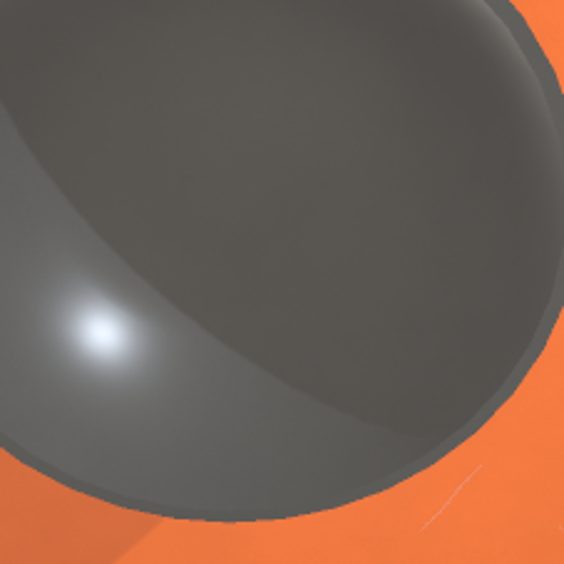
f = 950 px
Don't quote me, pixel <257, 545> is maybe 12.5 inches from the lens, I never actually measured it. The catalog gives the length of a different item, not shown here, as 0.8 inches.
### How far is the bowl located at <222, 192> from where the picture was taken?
Looks like 8.4 inches.

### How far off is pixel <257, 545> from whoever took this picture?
Roughly 10.5 inches.

